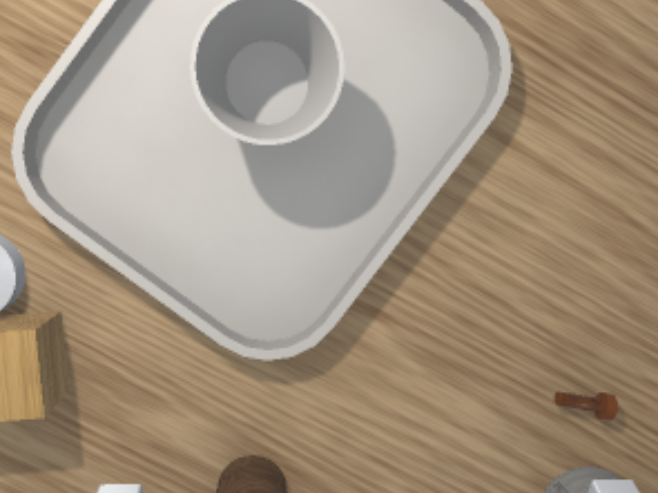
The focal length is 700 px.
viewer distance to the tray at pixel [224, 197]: 466 millimeters
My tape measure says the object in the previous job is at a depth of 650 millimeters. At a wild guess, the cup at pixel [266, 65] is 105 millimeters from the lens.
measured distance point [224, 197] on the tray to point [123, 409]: 163 millimeters
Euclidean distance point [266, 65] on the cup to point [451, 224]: 166 millimeters
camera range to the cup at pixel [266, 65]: 455 millimeters
